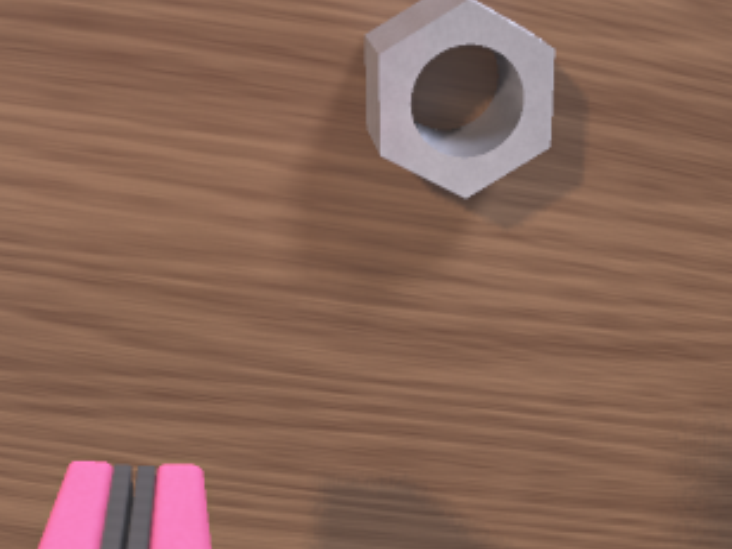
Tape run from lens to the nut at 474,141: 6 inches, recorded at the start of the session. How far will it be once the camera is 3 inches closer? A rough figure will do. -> 3 inches
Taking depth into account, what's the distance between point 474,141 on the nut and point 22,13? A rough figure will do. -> approx. 3 inches
